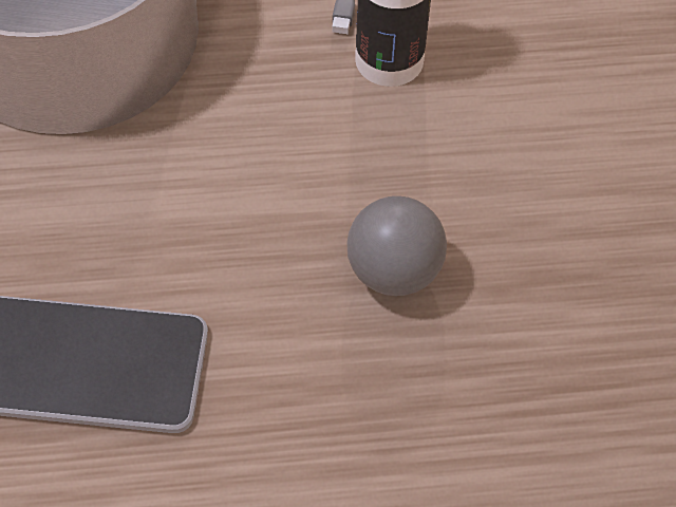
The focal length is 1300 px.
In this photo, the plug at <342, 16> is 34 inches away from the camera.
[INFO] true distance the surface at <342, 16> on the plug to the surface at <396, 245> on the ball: 8.3 inches
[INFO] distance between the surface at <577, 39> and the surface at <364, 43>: 5.9 inches
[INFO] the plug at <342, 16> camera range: 34 inches
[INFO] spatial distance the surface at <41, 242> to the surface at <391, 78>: 9.6 inches
